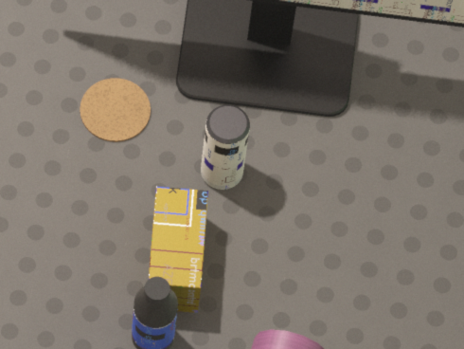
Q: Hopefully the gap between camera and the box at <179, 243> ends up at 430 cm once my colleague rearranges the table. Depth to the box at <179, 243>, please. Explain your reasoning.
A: Actual size ≈ 6.2 cm
Opposite edges: (152, 247), (203, 251)
Apparent size = √((203 − 152)² + (251 − 247)²) = 51 px
Focal length ≈ 2800 px
Depth = focal length × actual size ÷ apparent size = 2800 × 6.2 ÷ 51 = 340.4 cm
